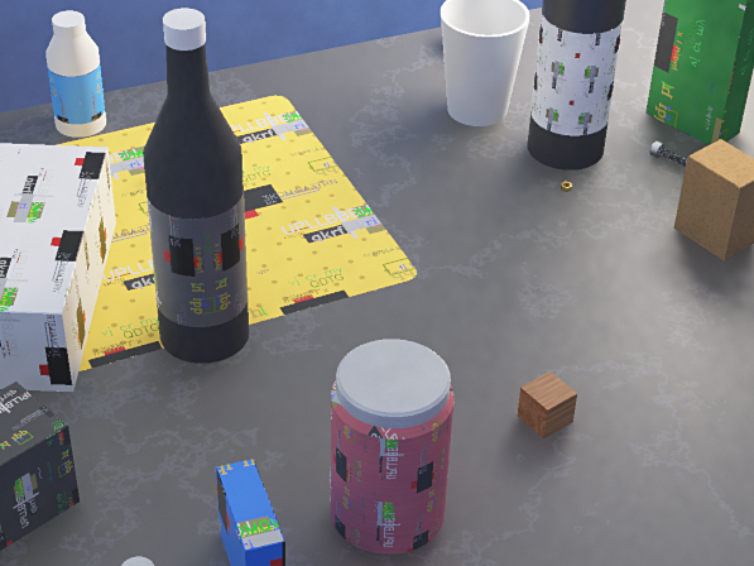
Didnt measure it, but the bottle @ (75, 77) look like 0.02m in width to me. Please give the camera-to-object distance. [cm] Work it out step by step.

Real size ≈ 4.8 cm
Edges: (50, 77), (100, 71)
Size in the image = sqrt((100 - 50)^2 + (77 - 71)^2) = 50 px
Focal length ≈ 1570 px
Depth = focal length * real size / size in the image = 1570 * 4.8 / 50 = 150.7 cm
